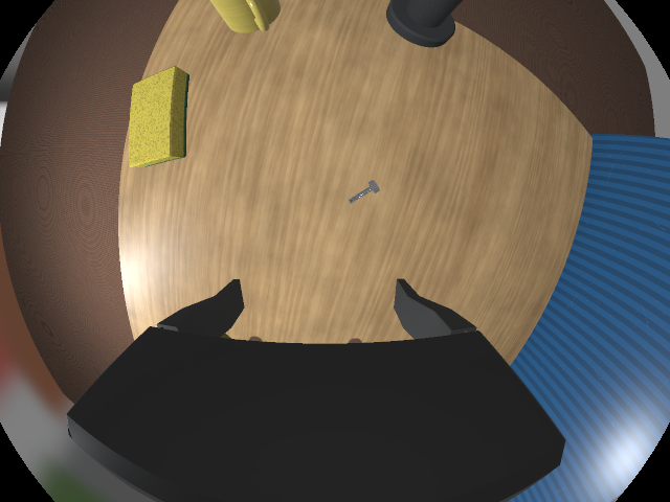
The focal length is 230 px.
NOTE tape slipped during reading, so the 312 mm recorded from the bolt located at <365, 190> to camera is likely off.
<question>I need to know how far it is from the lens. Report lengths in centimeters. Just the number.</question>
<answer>24.7</answer>
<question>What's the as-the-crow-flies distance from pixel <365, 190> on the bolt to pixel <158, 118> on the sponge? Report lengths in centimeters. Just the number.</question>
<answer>25.7</answer>
